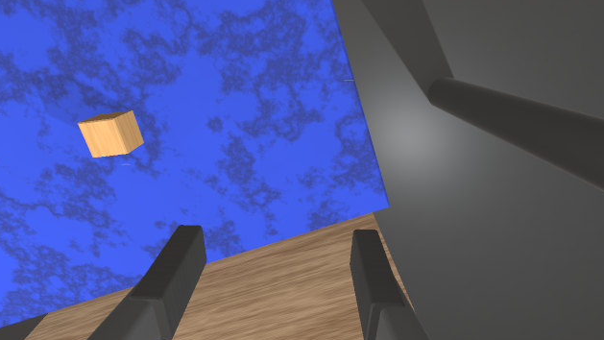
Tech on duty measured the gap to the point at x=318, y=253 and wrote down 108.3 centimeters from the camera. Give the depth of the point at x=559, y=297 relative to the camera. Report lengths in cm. approximately 167.8 centimeters
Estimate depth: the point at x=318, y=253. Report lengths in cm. 108.3 centimeters
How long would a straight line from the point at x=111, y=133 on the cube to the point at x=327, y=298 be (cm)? approximately 77.6 centimeters
